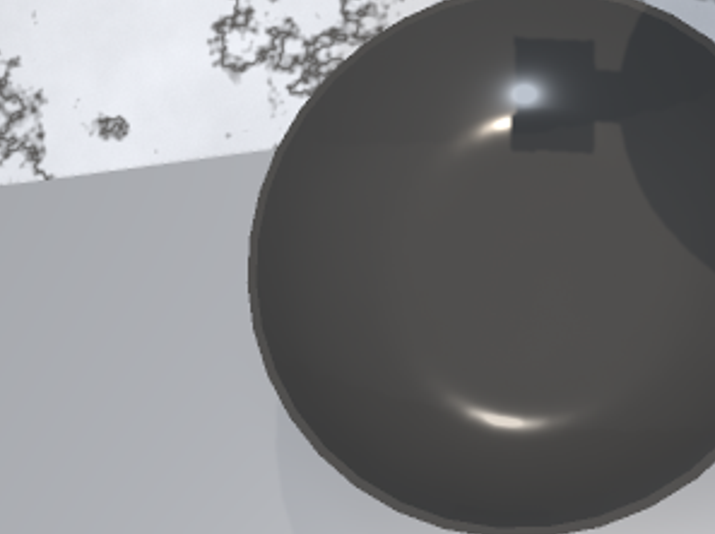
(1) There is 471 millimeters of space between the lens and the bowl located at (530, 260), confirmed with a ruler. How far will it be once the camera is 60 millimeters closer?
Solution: 411 millimeters
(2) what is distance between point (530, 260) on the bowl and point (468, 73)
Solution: 89 millimeters
